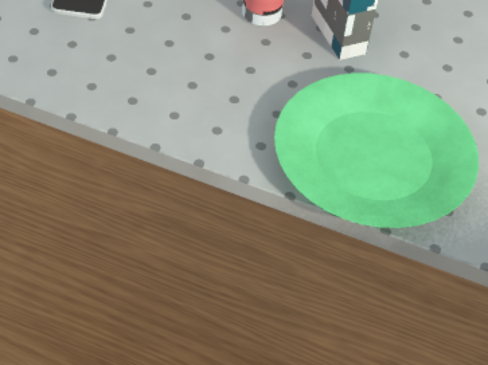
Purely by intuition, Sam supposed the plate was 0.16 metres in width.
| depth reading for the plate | 1.39 metres |
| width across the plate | 0.24 metres |
